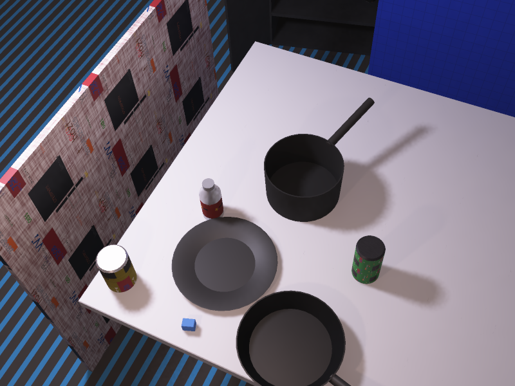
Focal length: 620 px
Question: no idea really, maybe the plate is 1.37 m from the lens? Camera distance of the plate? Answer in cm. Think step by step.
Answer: Real size ~ 25.6 cm
Opposite edges: (172, 264), (277, 264)
Apparent size = 277 - 172 = 105 px
Distance = focal length * real size / apparent size = 620 * 25.6 / 105 = 151.2 cm
